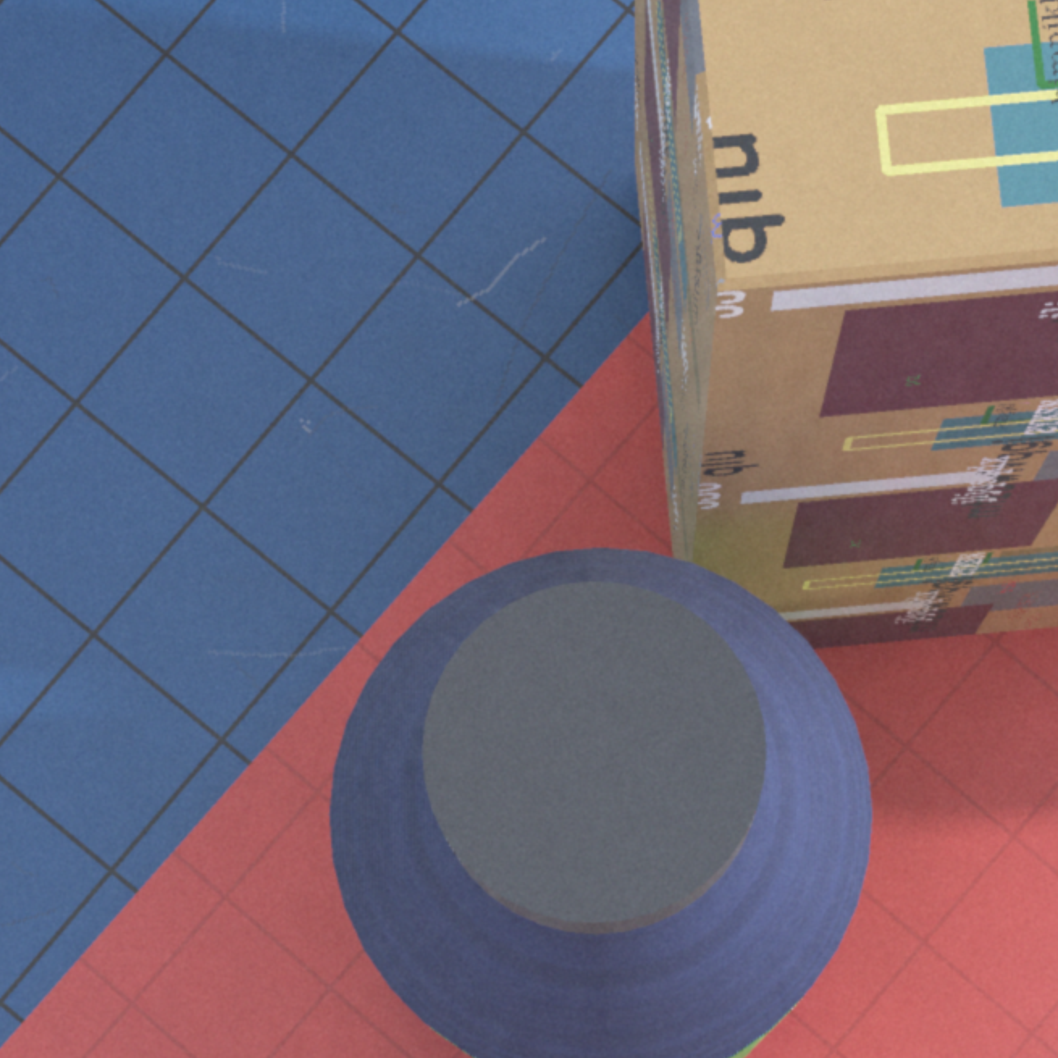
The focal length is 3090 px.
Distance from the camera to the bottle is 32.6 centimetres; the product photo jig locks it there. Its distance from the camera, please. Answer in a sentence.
The bottle has a depth from the camera of 32.6 centimetres.
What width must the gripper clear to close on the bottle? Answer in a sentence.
The physical width of the bottle comes out to 6.7 centimetres.
